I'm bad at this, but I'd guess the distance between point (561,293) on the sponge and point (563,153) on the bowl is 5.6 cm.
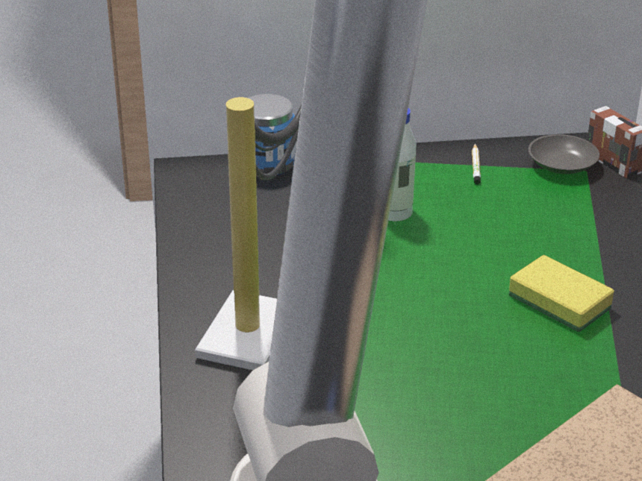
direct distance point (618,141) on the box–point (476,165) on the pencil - 19.4 cm
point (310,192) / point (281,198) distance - 69.8 cm
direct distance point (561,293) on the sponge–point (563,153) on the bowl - 36.8 cm
